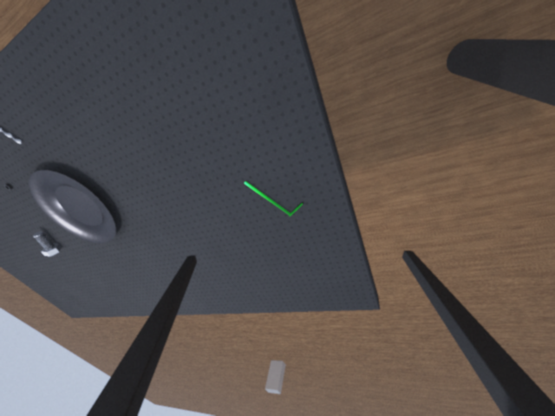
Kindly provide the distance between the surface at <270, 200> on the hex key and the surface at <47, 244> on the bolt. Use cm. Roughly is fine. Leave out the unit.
48
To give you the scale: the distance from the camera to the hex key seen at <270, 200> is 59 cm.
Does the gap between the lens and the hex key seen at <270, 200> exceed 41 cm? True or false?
true
